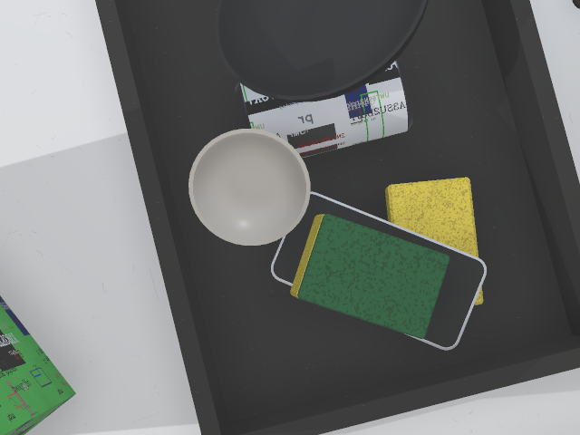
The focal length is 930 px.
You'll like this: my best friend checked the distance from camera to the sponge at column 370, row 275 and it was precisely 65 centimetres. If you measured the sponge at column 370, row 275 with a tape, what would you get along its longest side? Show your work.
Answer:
Distance from the camera ≈ 65.0 cm, as given
Edges: (303, 253), (437, 297)
Size in pixels = √((437 − 303)² + (297 − 253)²) = 141 px
Real size = distance from the camera × size in pixels ÷ focal length = 65.0 × 141 ÷ 930 = 9.9 cm
